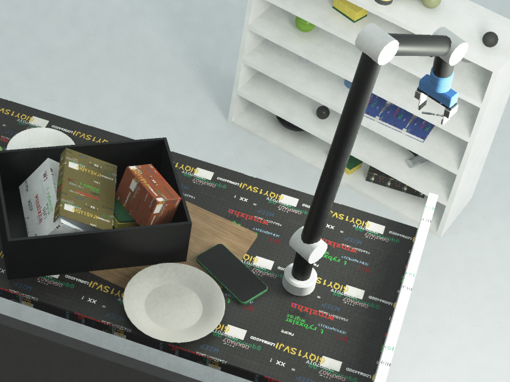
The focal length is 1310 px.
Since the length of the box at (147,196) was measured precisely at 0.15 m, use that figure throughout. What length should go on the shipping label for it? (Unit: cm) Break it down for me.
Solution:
Physical span = 15.0 cm (your figure)
Answer: 15.0 cm
